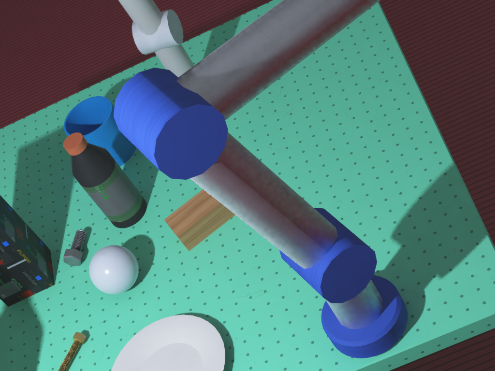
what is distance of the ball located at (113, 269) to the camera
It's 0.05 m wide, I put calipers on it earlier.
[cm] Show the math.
Physical size = 5.0 cm, as given
Endpoints: (90, 277), (137, 261)
Size in pixels = √((137 − 90)² + (277 − 261)²) = 50 px
Focal length ≈ 1090 px
Depth = focal length × physical size ÷ size in pixels = 1090 × 5.0 ÷ 50 = 109.0 cm
